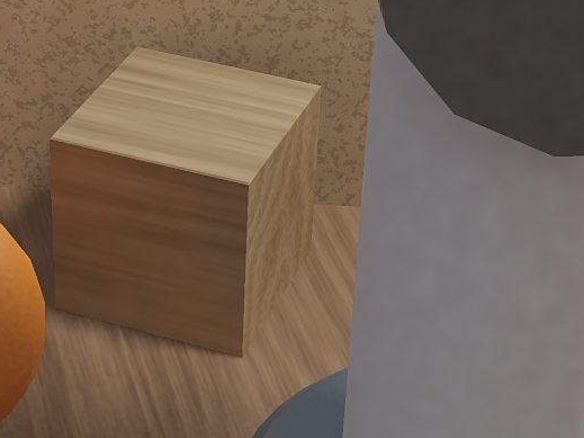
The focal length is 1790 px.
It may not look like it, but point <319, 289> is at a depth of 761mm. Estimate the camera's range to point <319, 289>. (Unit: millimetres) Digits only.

761

